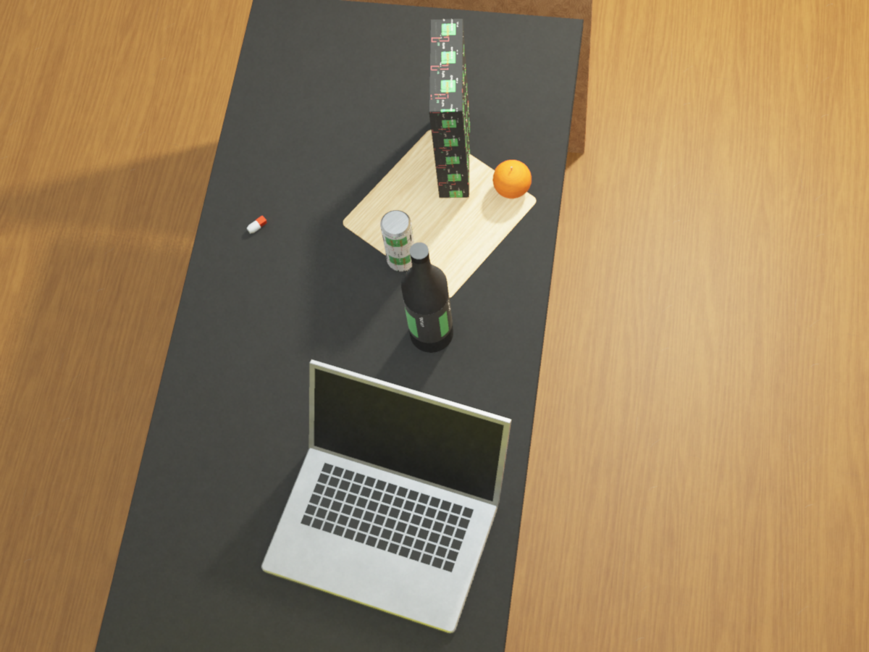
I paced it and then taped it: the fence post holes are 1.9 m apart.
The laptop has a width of 0.3 m.
